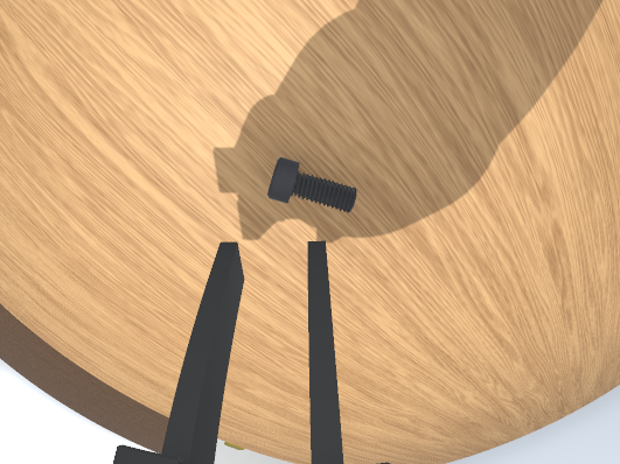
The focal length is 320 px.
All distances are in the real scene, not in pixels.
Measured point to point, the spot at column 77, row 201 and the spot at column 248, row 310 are 132 millimetres apart.
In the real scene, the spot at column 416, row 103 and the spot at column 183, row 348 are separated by 246 millimetres, point to point.
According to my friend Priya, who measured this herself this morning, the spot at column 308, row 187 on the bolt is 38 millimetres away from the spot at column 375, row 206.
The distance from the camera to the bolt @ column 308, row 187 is 134 millimetres.
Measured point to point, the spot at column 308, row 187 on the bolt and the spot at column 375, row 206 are 38 millimetres apart.
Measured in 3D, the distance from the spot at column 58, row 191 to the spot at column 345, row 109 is 178 millimetres.
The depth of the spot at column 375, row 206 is 152 millimetres.
